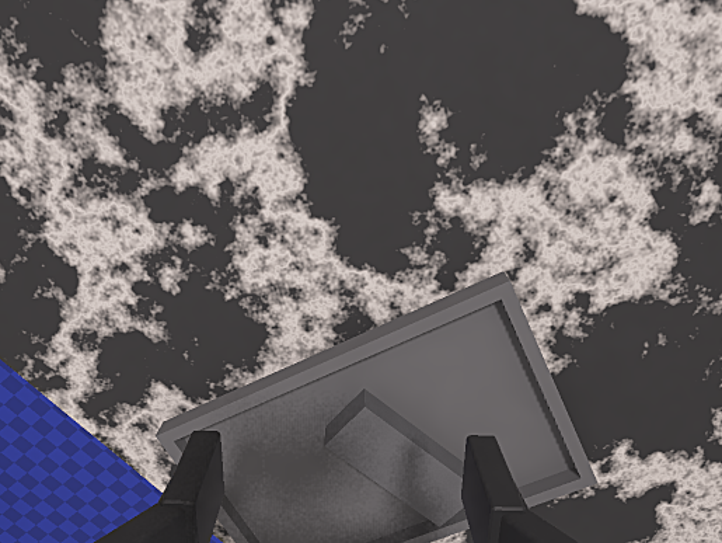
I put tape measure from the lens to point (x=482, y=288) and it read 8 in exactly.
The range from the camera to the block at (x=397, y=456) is 8.6 in.
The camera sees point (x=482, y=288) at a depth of 8 in.
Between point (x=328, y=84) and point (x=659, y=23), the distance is 4.1 in.
